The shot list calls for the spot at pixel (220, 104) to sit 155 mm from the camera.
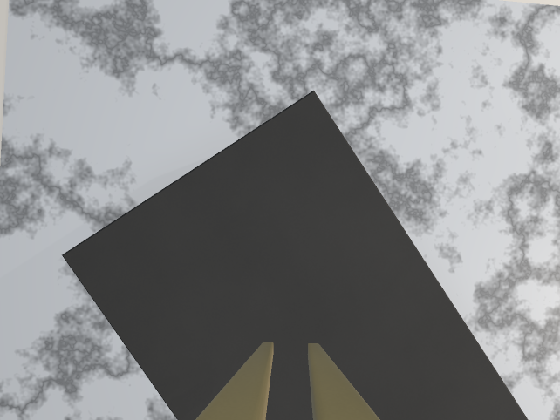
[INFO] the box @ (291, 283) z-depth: 161 mm
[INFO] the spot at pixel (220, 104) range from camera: 223 mm
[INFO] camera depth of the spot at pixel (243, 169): 159 mm
